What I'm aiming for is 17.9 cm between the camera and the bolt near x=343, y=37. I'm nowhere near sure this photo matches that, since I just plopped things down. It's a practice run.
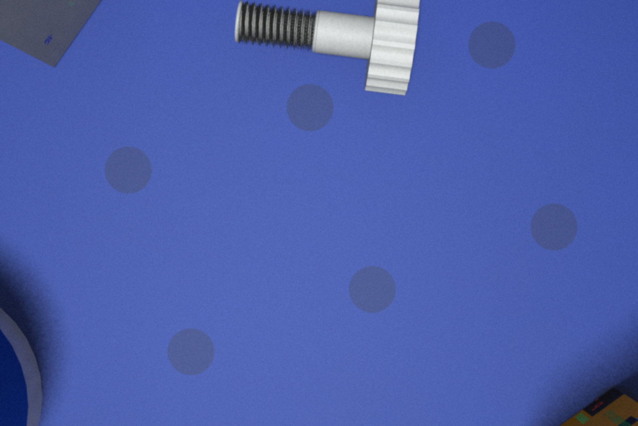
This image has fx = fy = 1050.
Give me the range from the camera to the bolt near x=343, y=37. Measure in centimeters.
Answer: 28.4 centimeters
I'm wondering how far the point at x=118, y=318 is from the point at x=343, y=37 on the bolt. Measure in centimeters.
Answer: 10.4 centimeters
